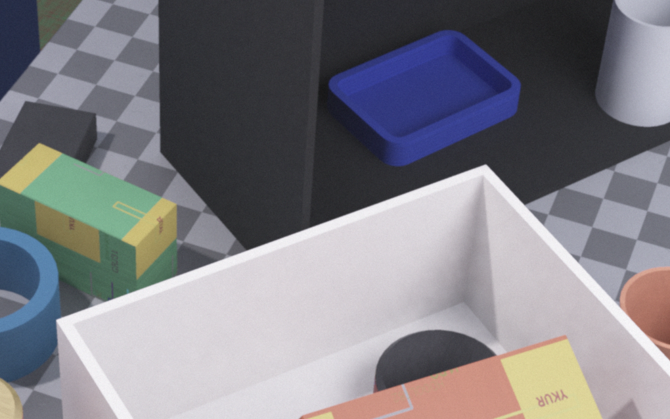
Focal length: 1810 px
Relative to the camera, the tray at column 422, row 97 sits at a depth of 138.8 cm.
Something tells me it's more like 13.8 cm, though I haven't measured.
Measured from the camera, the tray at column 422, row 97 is 138.8 cm away.
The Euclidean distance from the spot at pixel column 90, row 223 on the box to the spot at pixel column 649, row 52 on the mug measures 43.7 cm.
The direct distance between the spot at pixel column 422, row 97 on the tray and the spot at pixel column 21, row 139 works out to 30.8 cm.
